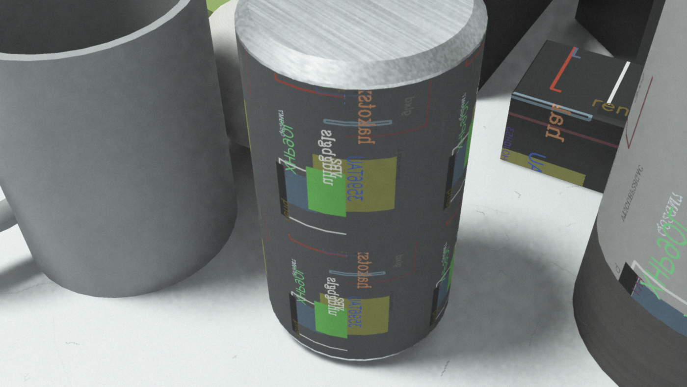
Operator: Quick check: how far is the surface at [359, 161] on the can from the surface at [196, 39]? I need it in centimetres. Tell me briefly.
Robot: roughly 7.9 cm
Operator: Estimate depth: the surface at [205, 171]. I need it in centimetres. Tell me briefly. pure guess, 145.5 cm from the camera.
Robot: The depth is 26.7 cm.
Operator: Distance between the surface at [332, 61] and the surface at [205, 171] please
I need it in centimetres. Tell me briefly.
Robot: About 10.4 cm.
